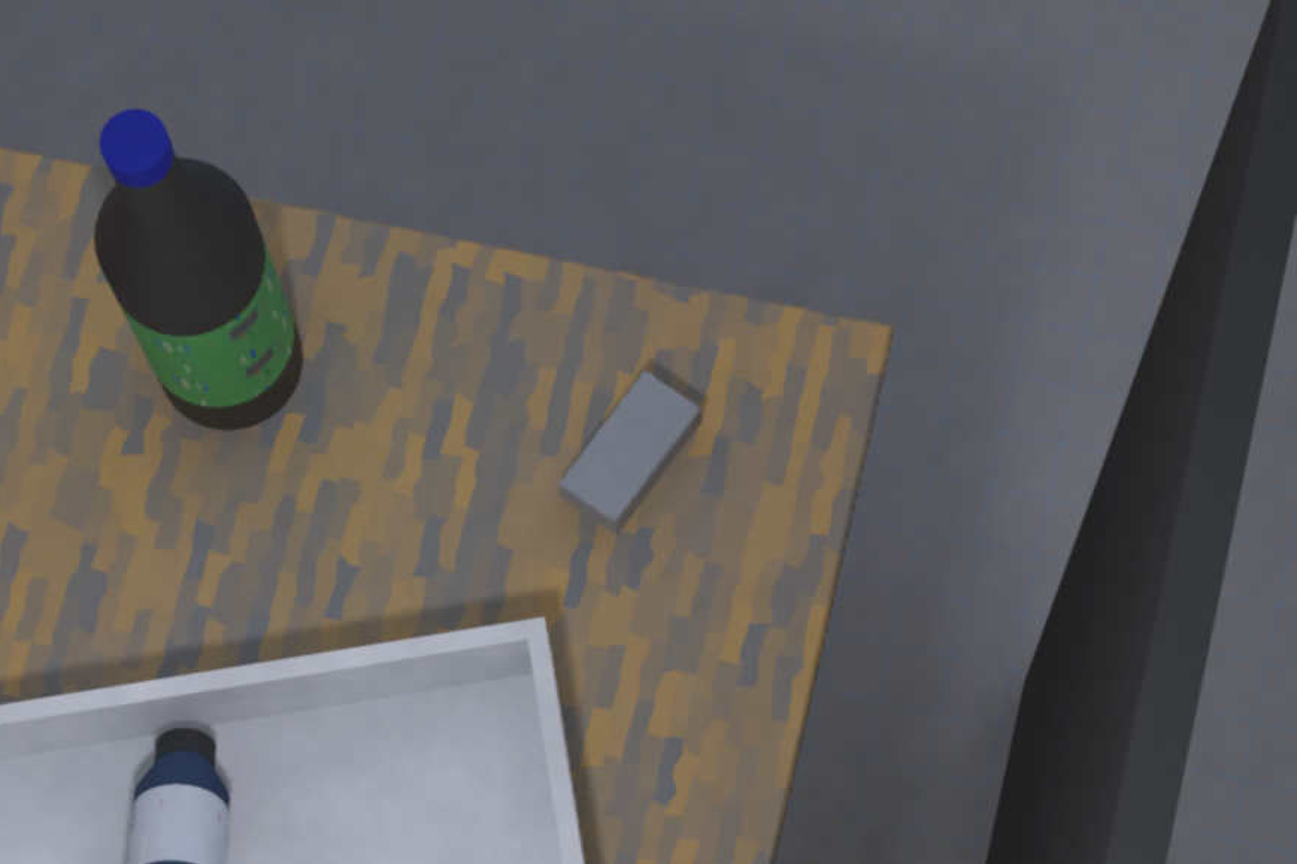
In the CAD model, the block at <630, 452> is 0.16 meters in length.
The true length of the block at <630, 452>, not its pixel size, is 0.16 meters.
